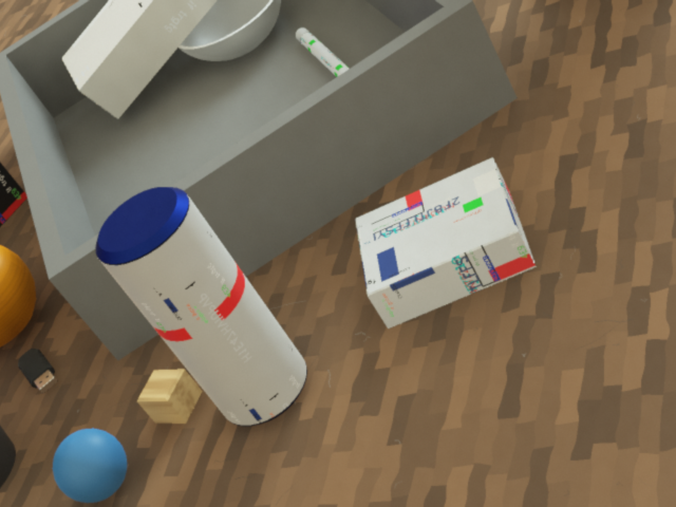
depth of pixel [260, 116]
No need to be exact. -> Approx. 0.86 metres
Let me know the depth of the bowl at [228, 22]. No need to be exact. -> Approx. 0.99 metres
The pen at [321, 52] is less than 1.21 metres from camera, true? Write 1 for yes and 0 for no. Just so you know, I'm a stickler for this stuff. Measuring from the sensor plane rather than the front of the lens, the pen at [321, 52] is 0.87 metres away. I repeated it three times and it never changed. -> 1
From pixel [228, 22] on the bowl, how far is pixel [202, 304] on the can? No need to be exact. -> Approx. 0.48 metres
